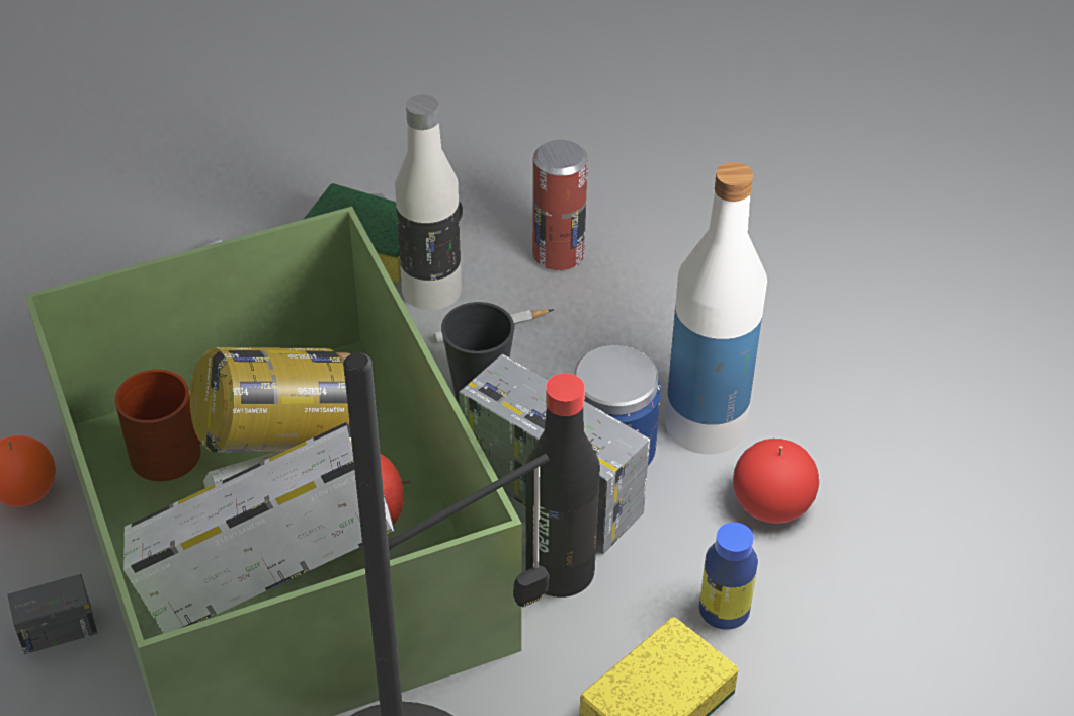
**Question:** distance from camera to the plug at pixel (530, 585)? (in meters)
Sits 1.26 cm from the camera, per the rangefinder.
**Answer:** Roughly 1.26 metres. The 1.26 cm figure must have the wrong number or unit.

